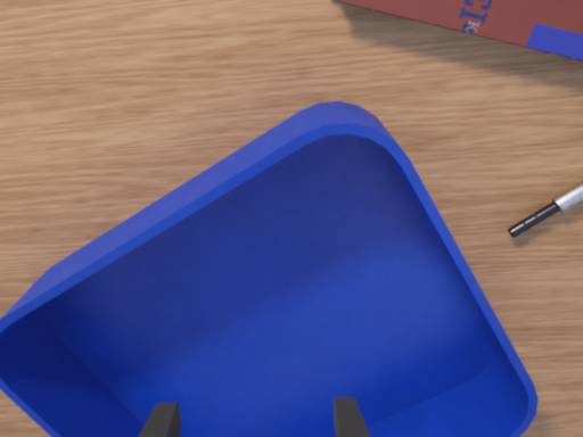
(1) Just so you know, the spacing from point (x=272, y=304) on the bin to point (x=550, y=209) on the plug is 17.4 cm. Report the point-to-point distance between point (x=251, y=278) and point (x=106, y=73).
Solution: 14.3 cm
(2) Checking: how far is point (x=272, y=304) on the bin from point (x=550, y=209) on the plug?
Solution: 17.4 cm
